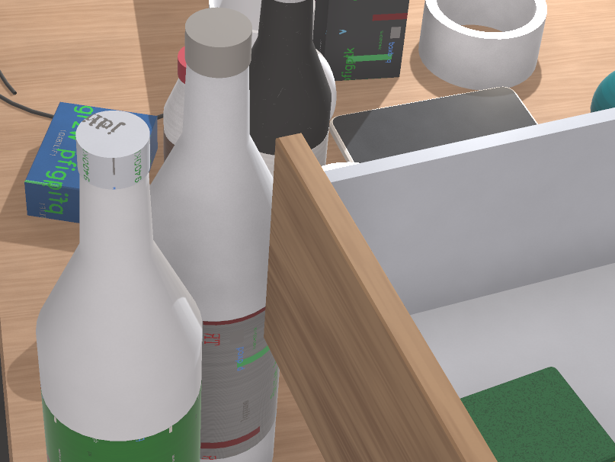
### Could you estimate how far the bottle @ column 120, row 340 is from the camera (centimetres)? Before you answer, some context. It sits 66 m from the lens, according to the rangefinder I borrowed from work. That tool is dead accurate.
It looks closer to 65.6 centimetres, so I'd double-check that 66 m.

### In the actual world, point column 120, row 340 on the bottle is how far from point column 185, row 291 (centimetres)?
~4.5 centimetres

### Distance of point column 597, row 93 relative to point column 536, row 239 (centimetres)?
~34.2 centimetres

